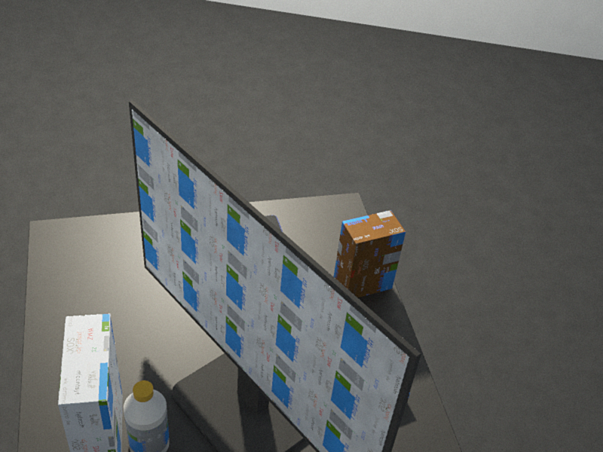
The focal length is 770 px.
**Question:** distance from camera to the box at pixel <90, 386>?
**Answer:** 106.3 cm

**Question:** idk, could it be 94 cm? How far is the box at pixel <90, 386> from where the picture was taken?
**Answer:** 106.3 cm

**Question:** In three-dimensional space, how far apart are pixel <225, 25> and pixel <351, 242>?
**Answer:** 251.3 cm

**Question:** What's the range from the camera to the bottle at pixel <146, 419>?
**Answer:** 115.2 cm

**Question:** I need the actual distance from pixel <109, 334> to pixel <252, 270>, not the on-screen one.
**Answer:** 24.8 cm

